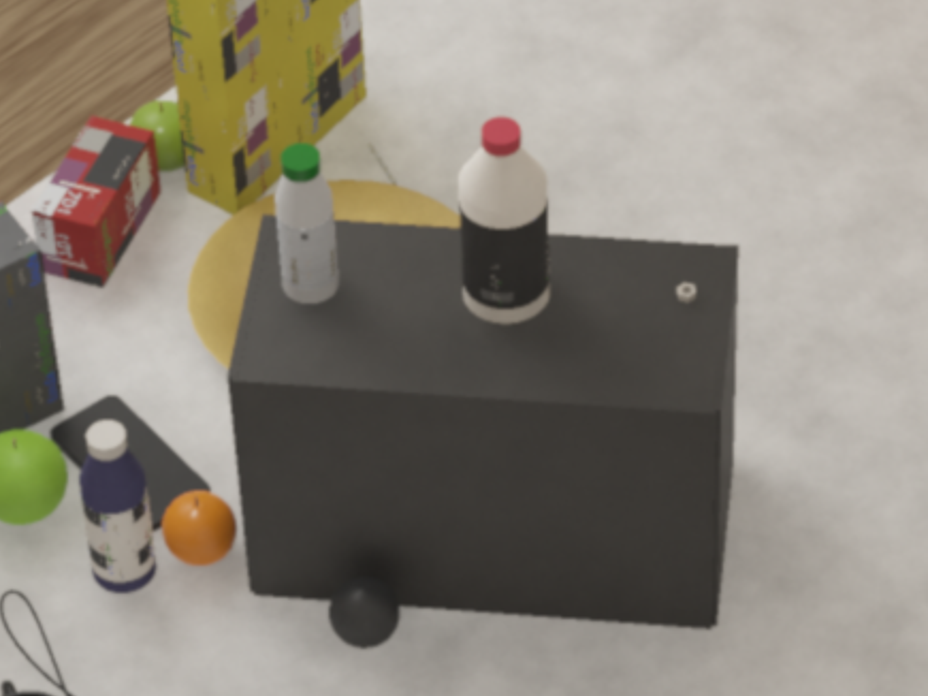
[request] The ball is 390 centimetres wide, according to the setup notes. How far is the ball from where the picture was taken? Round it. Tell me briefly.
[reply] Roughly 326 centimetres.
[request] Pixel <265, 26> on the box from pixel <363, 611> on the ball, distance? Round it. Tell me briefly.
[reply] About 56 centimetres apart.
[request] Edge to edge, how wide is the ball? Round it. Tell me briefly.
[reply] 390 centimetres can't be right. It looks like about 6 centimetres.
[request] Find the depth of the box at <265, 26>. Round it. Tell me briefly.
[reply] Roughly 354 centimetres.
